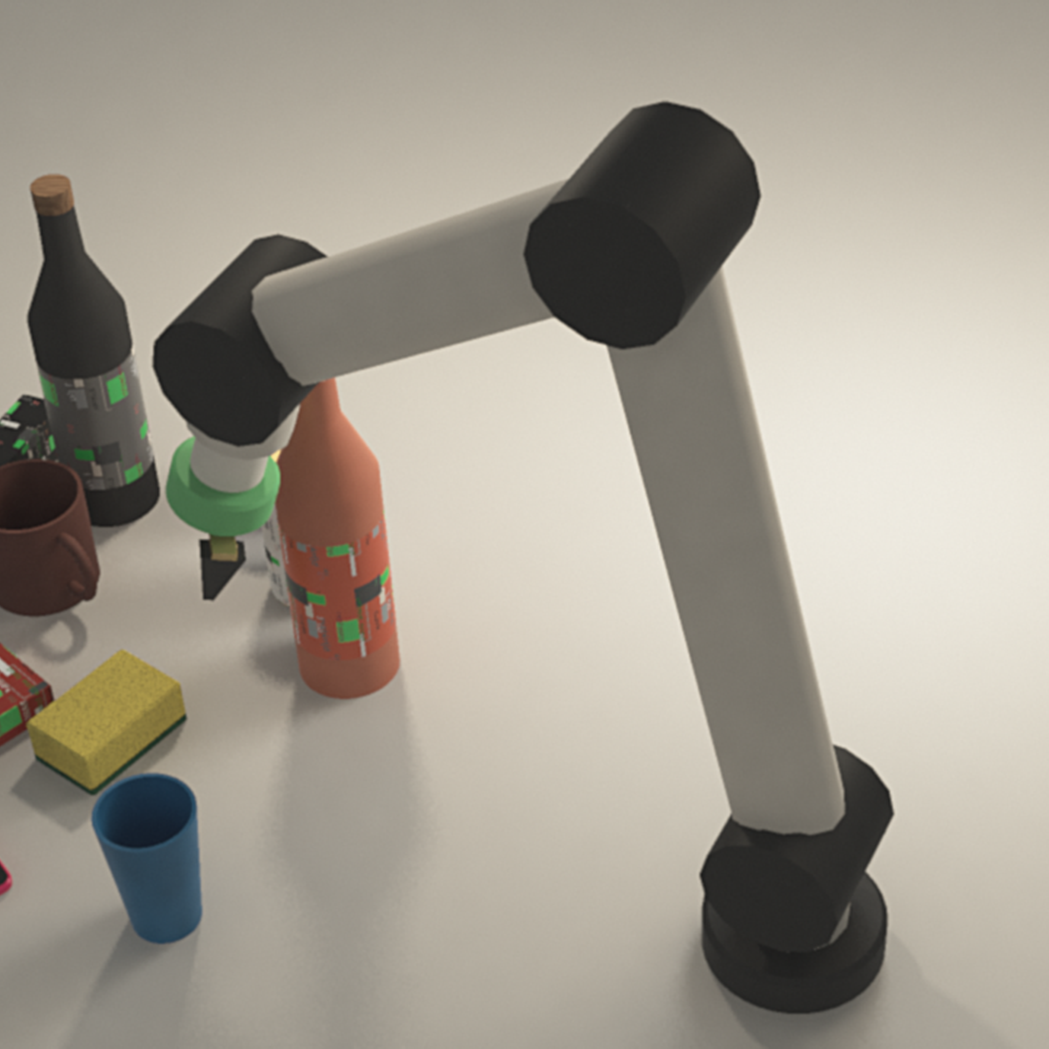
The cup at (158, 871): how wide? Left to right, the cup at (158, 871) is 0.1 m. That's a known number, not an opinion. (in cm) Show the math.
Actual span ~ 10.0 cm, as given
Answer: 10.0 cm
